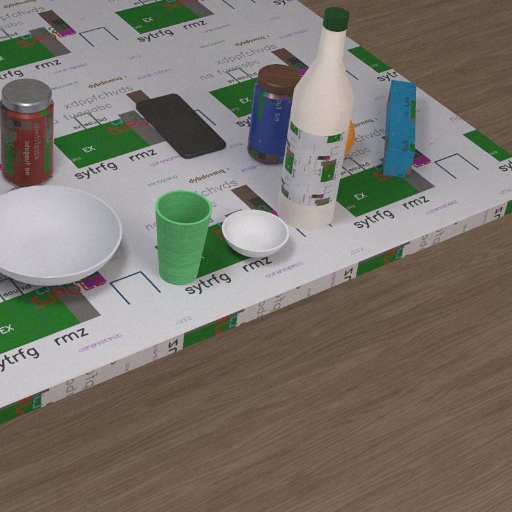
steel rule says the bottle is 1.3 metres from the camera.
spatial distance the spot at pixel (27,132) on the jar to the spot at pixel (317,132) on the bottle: 0.3 metres
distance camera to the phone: 1.5 metres
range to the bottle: 1.3 metres
